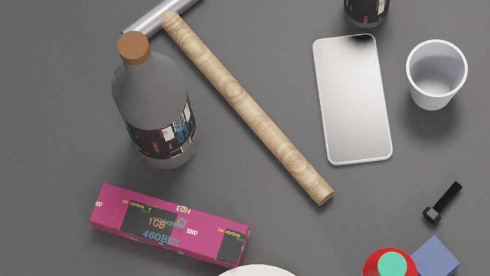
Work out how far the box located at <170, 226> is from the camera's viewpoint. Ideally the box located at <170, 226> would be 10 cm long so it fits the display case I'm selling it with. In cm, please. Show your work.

True size ≈ 17.8 cm
Edges: (95, 204), (244, 248)
Apparent size = √((244 − 95)² + (248 − 204)²) = 155 px
Focal length ≈ 1290 px
Distance from the camera = focal length × true size / apparent size = 1290 × 17.8 / 155 = 148.1 cm
